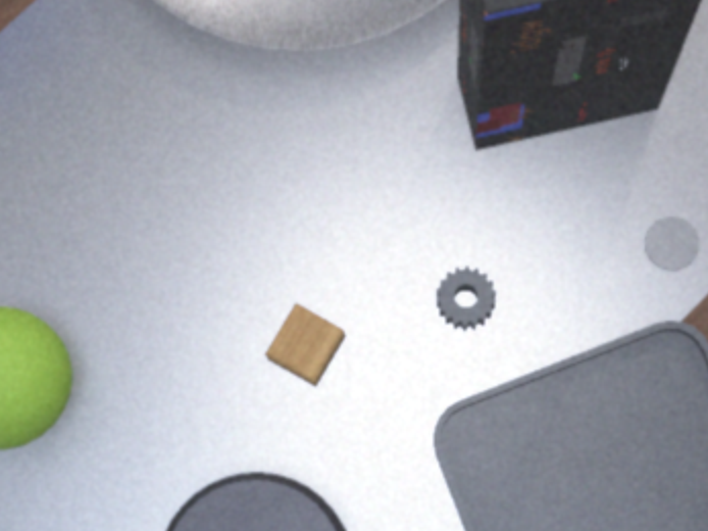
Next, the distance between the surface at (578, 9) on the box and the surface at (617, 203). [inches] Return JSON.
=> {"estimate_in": 6.6}
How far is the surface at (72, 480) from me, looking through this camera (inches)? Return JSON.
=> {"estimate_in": 31.8}
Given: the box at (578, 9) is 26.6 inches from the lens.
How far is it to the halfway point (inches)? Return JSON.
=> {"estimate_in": 13.3}
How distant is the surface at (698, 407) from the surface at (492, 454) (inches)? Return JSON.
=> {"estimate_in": 3.8}
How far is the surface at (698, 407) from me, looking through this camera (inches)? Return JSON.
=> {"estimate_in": 31.5}
